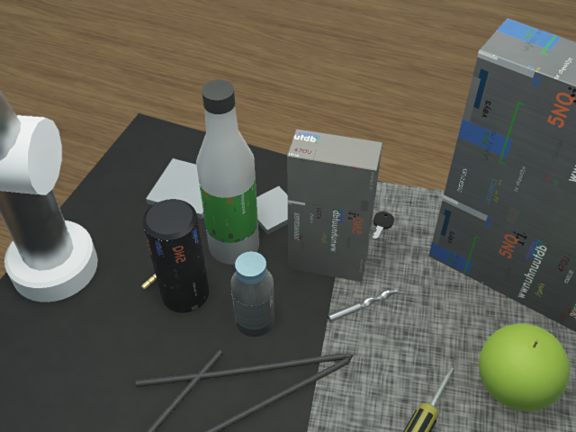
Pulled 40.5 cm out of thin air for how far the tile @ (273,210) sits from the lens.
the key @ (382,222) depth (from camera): 83 cm
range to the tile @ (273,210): 83.8 cm
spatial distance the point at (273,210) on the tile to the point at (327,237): 12.6 cm
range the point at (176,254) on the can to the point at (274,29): 201.1 cm
